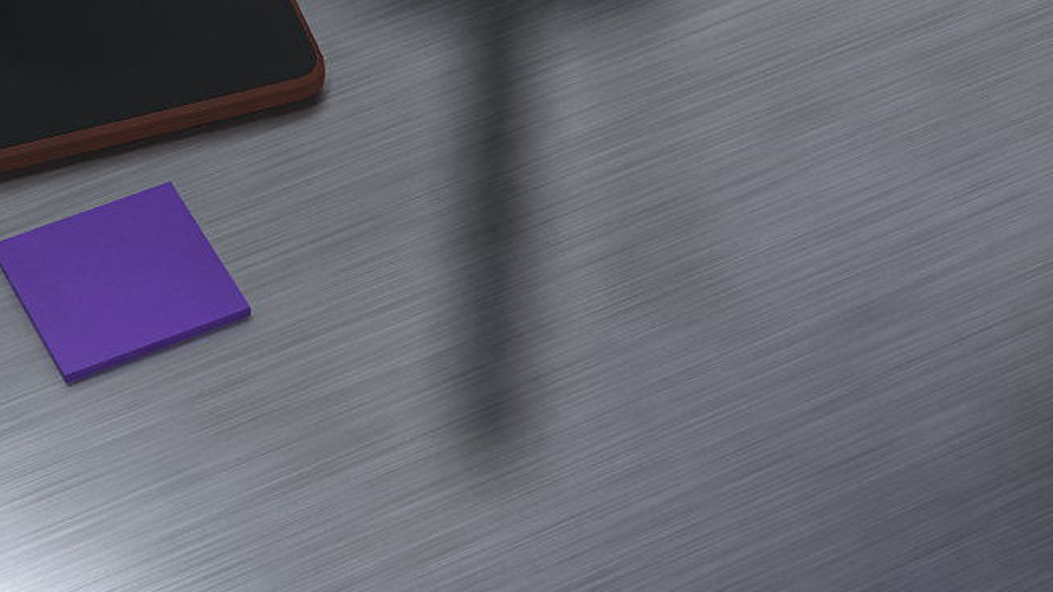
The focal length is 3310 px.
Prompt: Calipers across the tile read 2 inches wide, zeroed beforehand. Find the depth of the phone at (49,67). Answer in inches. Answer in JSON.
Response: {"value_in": 35.6}

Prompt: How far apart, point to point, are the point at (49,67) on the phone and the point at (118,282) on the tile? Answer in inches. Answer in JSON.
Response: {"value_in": 3.1}

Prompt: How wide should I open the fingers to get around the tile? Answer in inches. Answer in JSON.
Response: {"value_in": 2}

